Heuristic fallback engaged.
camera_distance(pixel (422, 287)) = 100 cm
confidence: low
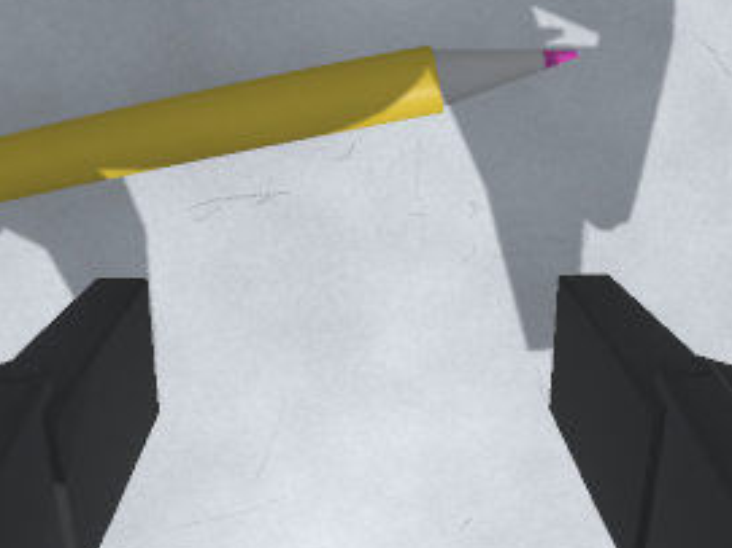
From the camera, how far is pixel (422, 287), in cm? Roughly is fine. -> about 15 cm
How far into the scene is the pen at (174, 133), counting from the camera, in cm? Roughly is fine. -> about 13 cm
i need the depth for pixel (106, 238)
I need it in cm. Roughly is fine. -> about 14 cm
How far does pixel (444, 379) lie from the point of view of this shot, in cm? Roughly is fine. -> about 15 cm
